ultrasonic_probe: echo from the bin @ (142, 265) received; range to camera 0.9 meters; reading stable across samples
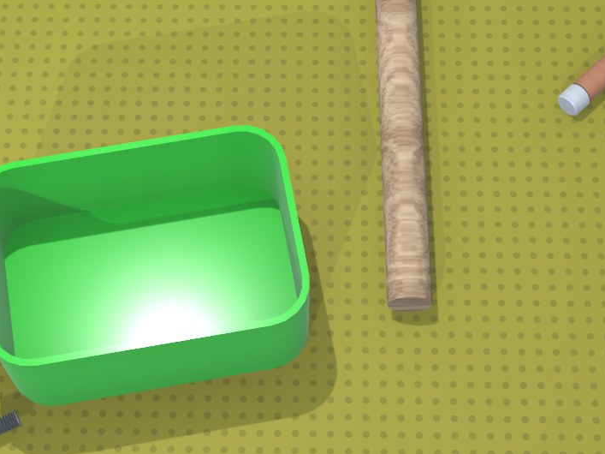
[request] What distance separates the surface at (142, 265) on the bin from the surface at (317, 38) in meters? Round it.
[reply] Approx. 0.2 meters
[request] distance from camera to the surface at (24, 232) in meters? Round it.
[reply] Approx. 0.91 meters
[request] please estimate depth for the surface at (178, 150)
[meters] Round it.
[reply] Approx. 0.86 meters
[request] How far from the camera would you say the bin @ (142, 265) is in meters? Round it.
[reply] 0.9 meters
